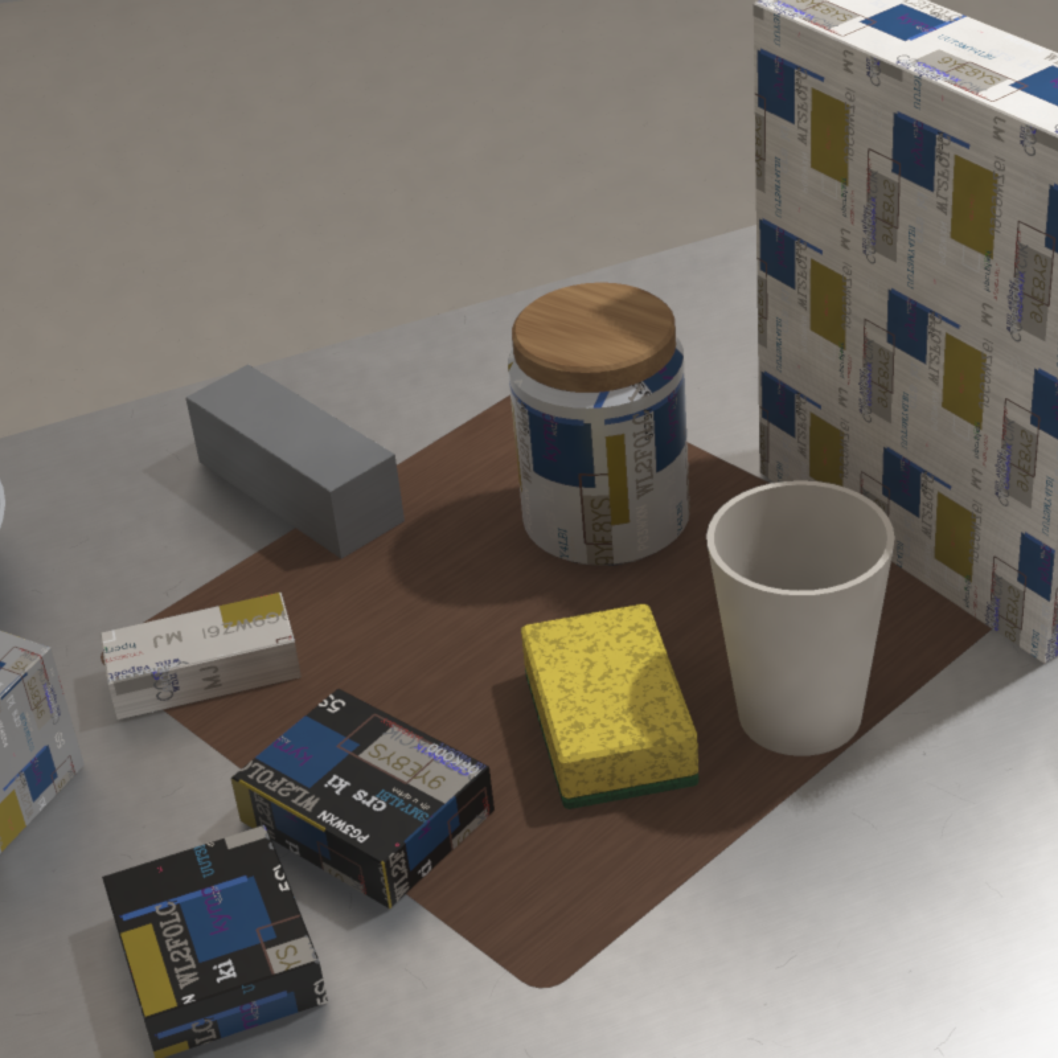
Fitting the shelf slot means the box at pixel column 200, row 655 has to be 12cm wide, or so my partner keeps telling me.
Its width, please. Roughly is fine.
Just about 4cm.
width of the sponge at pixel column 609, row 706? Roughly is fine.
Around 6cm across.
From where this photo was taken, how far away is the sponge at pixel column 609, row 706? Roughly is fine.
The camera is 94cm from the sponge at pixel column 609, row 706.
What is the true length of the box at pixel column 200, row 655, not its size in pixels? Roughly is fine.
I make the box at pixel column 200, row 655 about 9cm.
